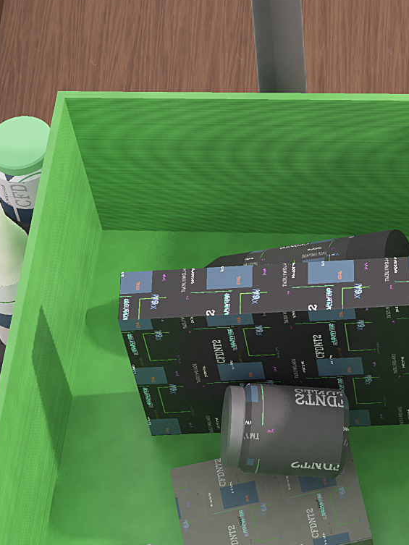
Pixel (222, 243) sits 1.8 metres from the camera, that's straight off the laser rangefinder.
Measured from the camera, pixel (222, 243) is 1.8 metres away.
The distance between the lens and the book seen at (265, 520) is 1.63 metres.
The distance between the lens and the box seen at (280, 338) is 1.59 metres.
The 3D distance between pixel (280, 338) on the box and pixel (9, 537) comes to 0.23 metres.
